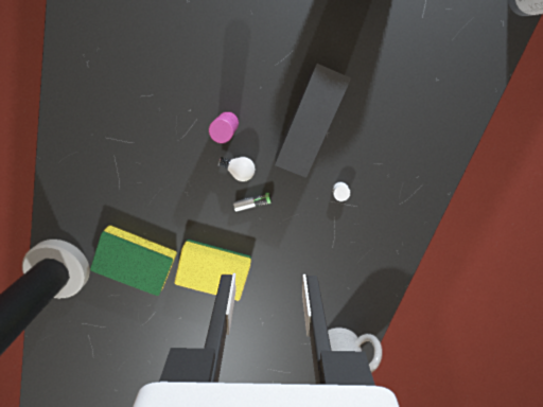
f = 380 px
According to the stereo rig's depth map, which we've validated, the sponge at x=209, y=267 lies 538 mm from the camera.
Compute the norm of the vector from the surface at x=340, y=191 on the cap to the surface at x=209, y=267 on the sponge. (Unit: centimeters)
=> 21.1 cm
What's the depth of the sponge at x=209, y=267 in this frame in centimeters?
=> 53.8 cm
